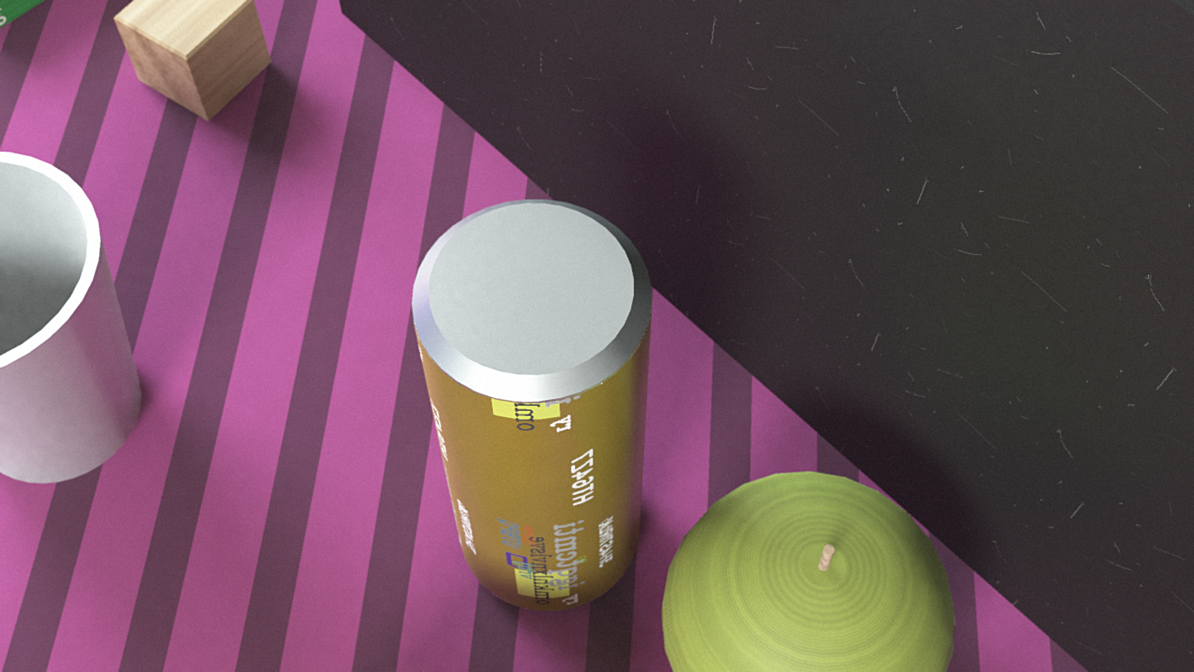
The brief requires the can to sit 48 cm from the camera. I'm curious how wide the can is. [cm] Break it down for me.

Depth ≈ 33.8 cm
Endpoints: (431, 405), (646, 405)
Apparent span = 646 - 431 = 215 px
Focal length ≈ 1460 px
Real span = depth * apparent span / focal length = 33.8 * 215 / 1460 = 5.0 cm
